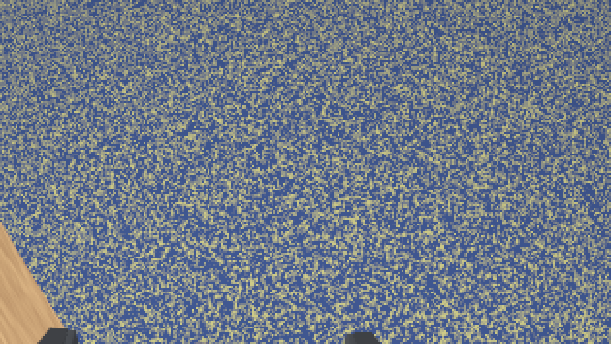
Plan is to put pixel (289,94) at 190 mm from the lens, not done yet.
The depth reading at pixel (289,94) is 203 mm.
